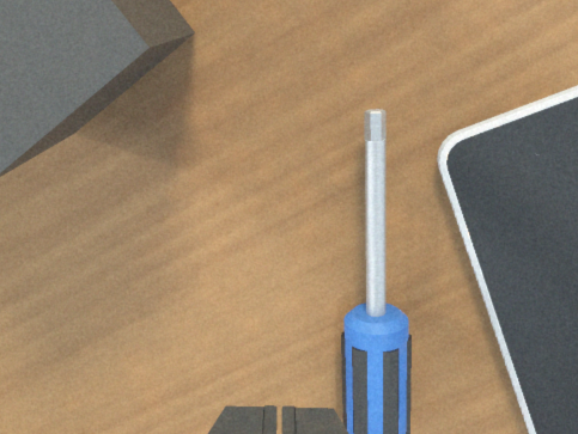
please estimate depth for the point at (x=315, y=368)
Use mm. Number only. 276
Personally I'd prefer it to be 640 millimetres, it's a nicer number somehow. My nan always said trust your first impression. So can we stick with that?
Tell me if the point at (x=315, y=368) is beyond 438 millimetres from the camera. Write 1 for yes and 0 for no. 0
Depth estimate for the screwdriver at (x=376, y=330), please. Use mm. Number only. 243
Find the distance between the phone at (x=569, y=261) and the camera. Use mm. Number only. 250
